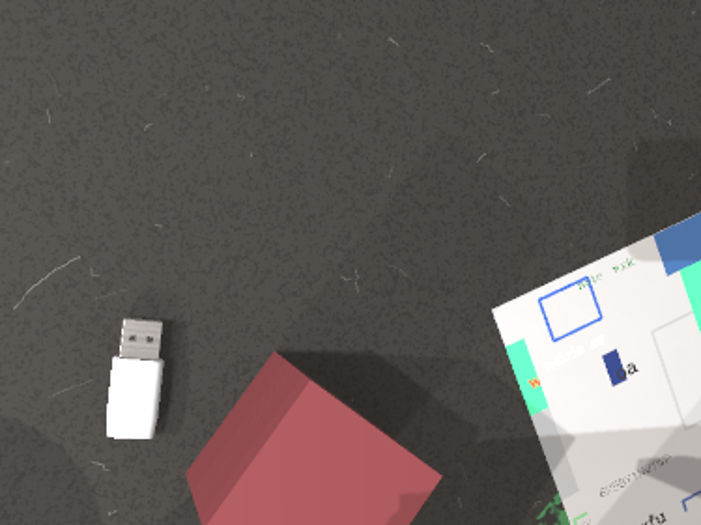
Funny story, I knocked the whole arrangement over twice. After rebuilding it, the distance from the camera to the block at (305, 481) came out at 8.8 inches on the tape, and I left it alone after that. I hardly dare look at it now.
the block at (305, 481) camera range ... 8.8 inches
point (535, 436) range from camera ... 11.8 inches
